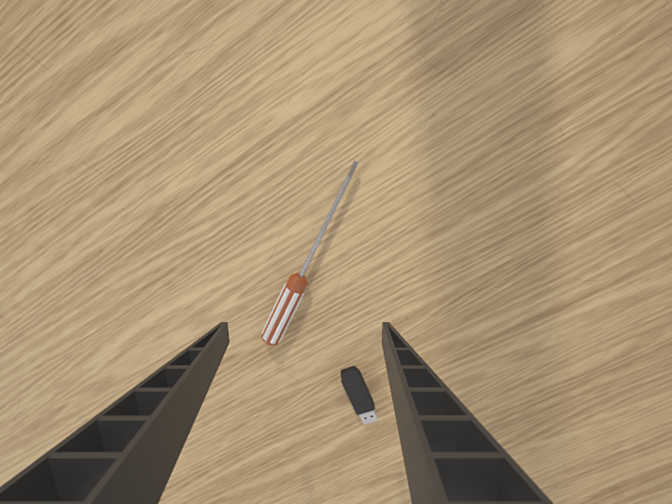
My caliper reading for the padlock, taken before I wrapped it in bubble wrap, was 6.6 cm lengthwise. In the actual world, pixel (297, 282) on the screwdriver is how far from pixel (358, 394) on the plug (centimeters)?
About 10.4 cm.
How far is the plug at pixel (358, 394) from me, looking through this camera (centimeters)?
About 27.3 cm.
